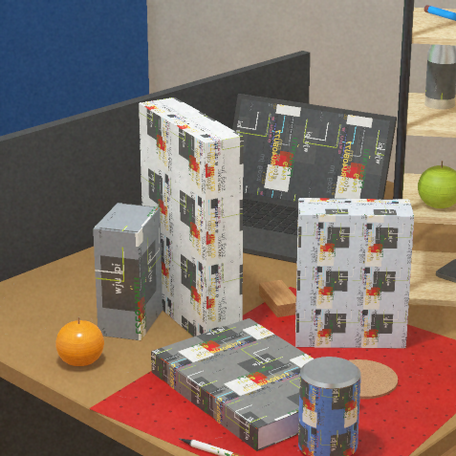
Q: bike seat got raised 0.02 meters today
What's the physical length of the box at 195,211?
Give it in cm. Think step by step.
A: Distance ≈ 179.4 cm
Edge pixels: (190, 107), (196, 335)
Apparent size = sqrt((196 - 190)^2 + (335 - 107)^2) = 228 px
Focal length ≈ 1250 px
Actual size = distance * apparent size / focal length = 179.4 * 228 / 1250 = 32.7 cm
